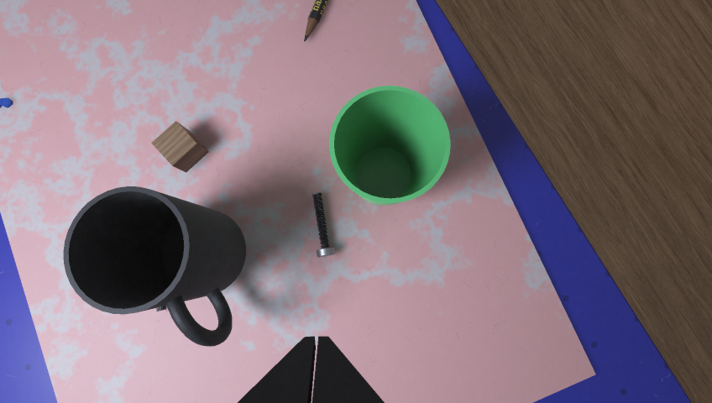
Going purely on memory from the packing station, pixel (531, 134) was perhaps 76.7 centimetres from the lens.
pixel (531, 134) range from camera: 119.3 centimetres
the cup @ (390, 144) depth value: 34.5 centimetres
